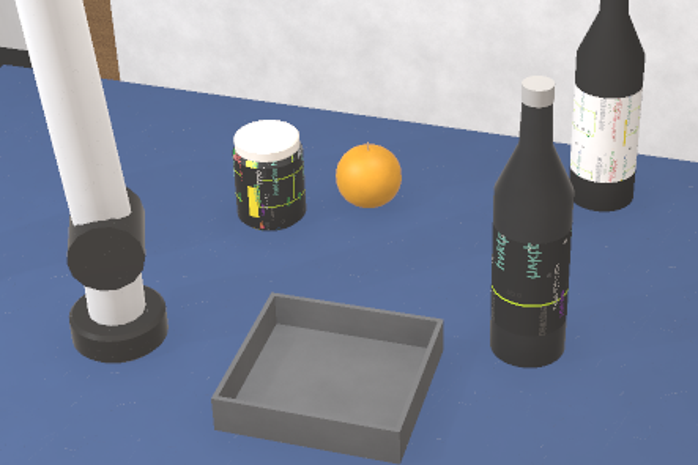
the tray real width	0.19 meters
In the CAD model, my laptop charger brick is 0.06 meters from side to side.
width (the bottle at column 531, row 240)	0.07 meters
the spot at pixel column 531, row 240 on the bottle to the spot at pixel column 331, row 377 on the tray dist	0.25 meters
